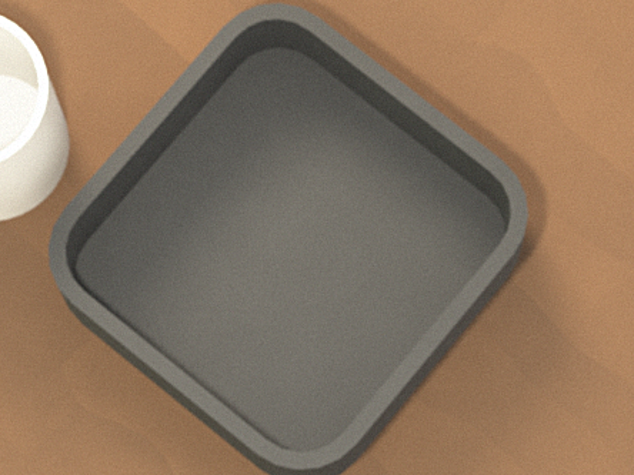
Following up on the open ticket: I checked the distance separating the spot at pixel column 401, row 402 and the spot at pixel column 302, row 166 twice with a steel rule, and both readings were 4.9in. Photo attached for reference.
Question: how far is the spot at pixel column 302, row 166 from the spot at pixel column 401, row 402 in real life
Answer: 4.9in.

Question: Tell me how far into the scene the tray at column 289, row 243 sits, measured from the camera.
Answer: Roughly 49.8in.

